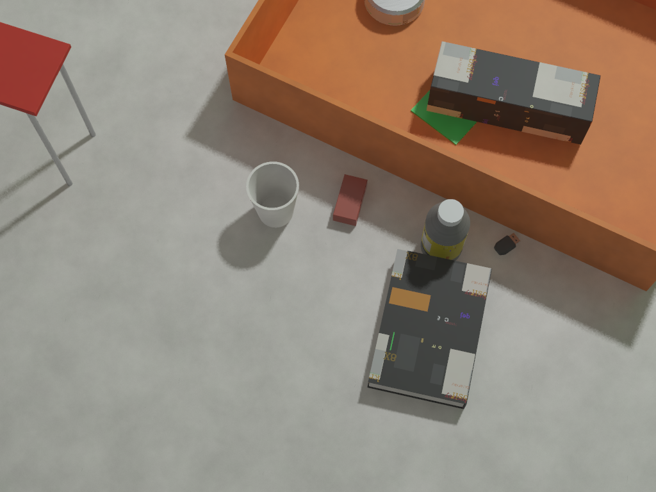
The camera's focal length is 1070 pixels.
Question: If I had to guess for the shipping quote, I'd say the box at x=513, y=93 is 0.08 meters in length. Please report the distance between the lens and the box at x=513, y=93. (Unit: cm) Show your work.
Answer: Real size ≈ 21.0 cm
Edge pixels: (433, 76), (594, 110)
Apparent size = sqrt((594 - 433)^2 + (110 - 76)^2) = 165 px
Depth = focal length * real size / apparent size = 1070 * 21.0 / 165 = 136.2 cm
